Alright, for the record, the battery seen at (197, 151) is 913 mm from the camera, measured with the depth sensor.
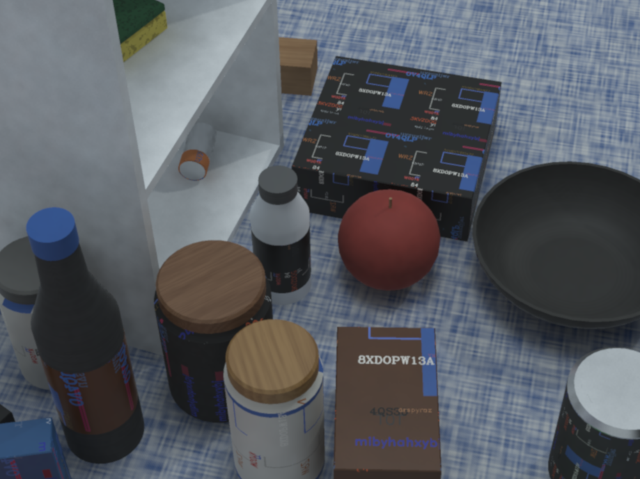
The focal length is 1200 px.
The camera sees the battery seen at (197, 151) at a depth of 913 mm.
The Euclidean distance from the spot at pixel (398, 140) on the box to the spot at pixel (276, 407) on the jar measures 292 mm.
